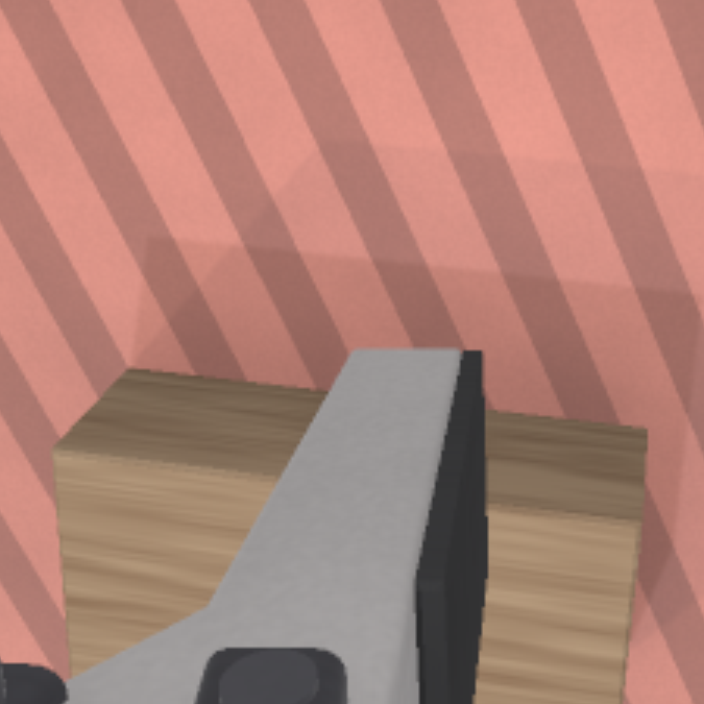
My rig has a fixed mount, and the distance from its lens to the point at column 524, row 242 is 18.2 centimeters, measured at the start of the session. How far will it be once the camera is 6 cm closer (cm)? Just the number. 12.2
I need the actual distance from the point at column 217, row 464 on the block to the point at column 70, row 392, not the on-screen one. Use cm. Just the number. 4.4
